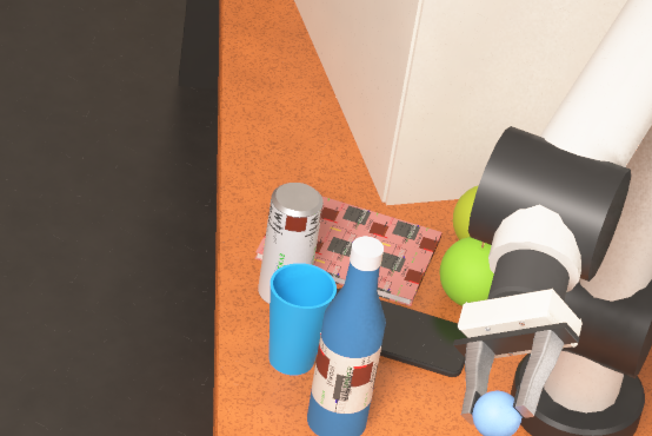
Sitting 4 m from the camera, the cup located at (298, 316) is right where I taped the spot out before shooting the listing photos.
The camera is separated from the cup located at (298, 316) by 4 m.
